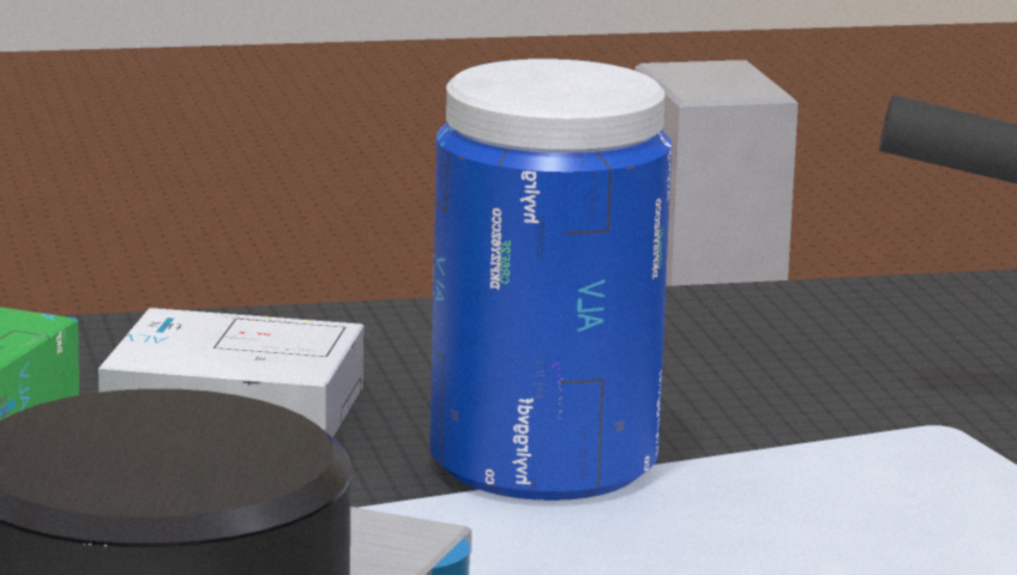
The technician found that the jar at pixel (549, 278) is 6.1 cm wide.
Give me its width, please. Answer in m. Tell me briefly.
The jar at pixel (549, 278) has a width of 0.061 m.
